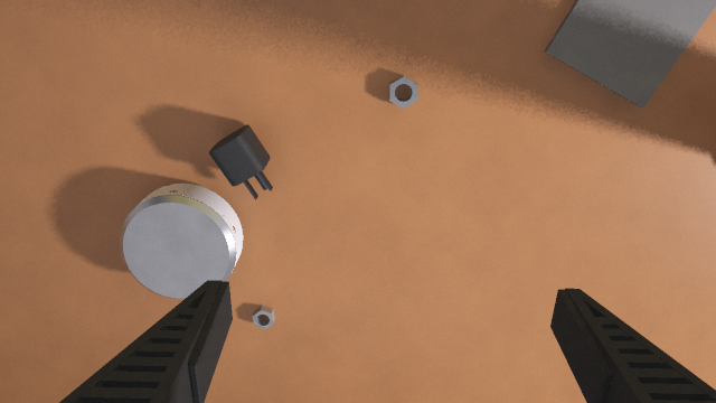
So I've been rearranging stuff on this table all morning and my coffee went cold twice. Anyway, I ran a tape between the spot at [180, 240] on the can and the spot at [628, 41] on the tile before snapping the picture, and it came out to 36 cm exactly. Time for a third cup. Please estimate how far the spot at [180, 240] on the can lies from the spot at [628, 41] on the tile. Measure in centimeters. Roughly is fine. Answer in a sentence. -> A straight line from the spot at [180, 240] on the can to the spot at [628, 41] on the tile would be 36 cm long.
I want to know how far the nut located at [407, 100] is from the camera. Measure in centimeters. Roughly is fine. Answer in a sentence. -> The camera sees the nut located at [407, 100] at a depth of 41 cm.
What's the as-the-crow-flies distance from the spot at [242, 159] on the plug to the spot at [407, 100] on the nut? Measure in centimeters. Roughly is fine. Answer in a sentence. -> Measured in 3D, the distance from the spot at [242, 159] on the plug to the spot at [407, 100] on the nut is 13 cm.
